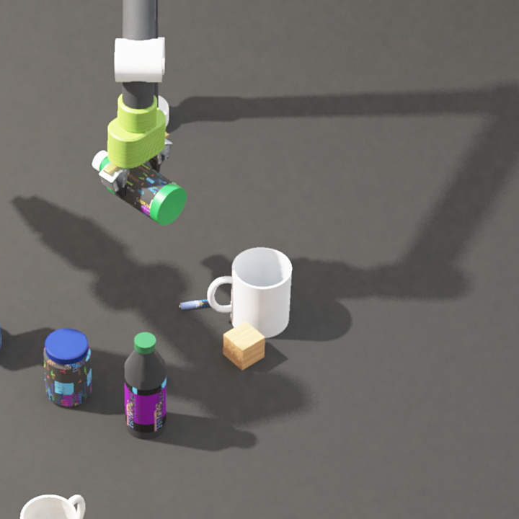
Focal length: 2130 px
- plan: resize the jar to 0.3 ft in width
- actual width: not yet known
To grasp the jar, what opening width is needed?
approximately 0.2 ft
